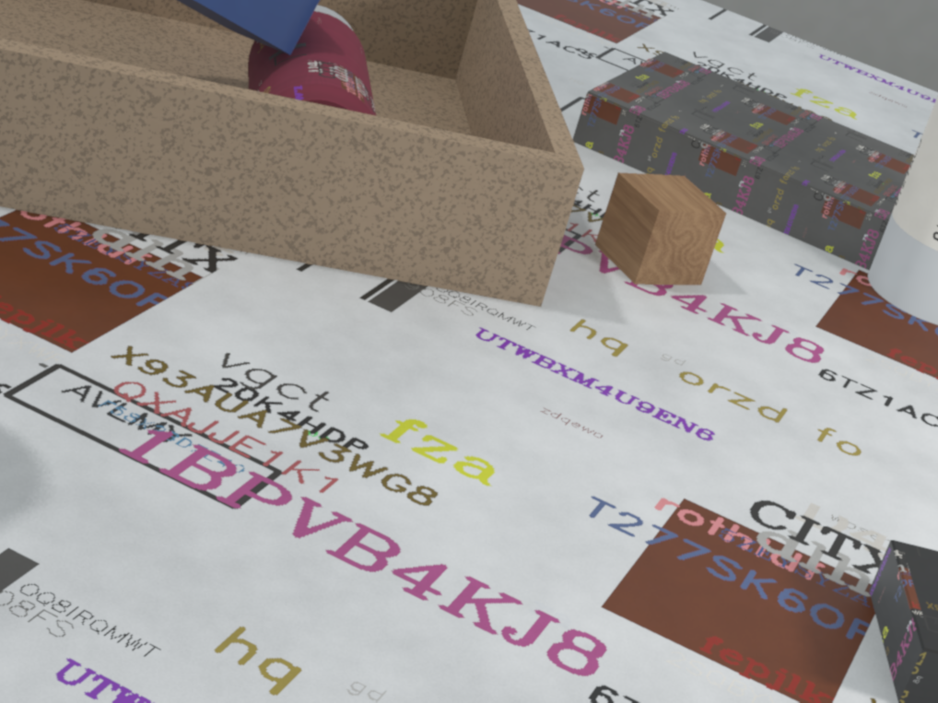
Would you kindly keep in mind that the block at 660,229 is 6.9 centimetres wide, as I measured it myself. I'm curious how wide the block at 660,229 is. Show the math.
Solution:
True size ≈ 6.9 cm, as given
There's nothing to calculate: the width is 6.9 cm.
